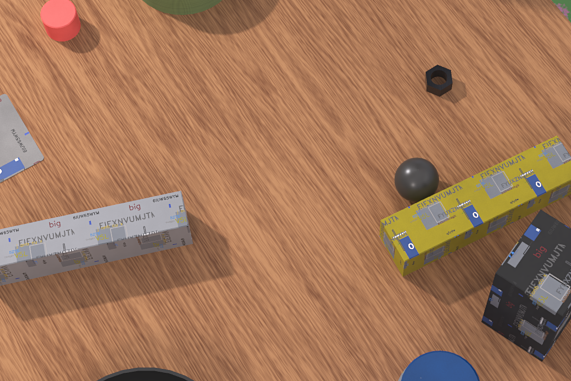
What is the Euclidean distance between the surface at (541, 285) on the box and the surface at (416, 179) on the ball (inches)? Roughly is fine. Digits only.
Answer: 7
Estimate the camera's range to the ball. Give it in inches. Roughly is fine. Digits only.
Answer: 50
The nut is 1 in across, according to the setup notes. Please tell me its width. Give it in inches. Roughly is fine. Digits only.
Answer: 1
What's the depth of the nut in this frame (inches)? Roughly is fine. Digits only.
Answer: 50
